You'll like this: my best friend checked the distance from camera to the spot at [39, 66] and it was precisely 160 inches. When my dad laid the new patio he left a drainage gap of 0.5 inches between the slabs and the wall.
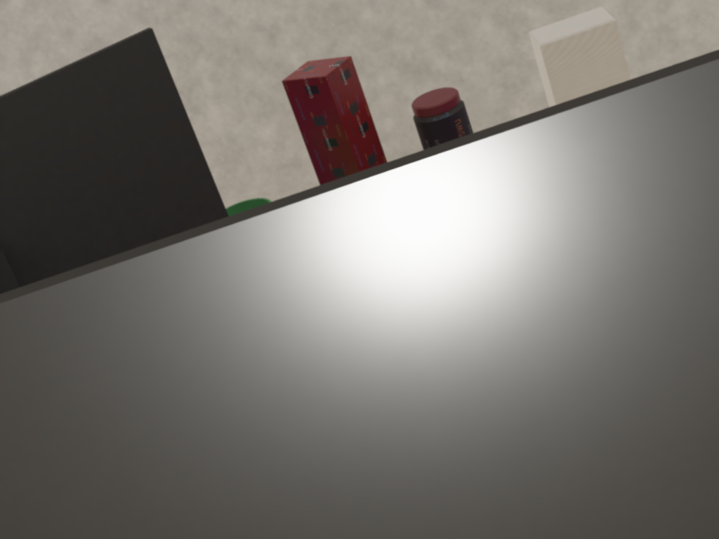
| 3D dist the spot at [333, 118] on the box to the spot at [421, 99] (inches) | 5.2 |
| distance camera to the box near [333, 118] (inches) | 67.3 |
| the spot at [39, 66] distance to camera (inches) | 160 |
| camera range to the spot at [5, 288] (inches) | 50.5 |
